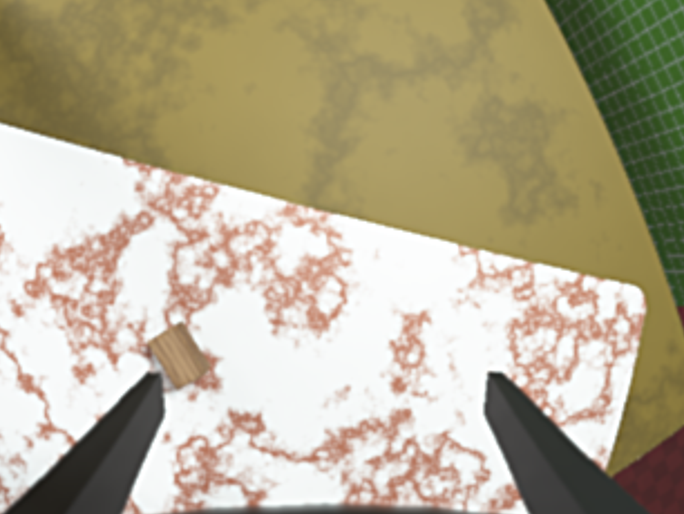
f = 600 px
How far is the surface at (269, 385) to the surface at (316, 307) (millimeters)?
60 millimetres.
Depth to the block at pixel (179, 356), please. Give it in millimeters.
346 millimetres.
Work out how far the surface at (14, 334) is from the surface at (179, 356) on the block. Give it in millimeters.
125 millimetres.
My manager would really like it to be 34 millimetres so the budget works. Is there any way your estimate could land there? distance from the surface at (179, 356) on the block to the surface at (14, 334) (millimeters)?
125 millimetres.
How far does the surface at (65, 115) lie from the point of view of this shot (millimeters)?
366 millimetres.
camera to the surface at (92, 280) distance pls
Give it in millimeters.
368 millimetres.
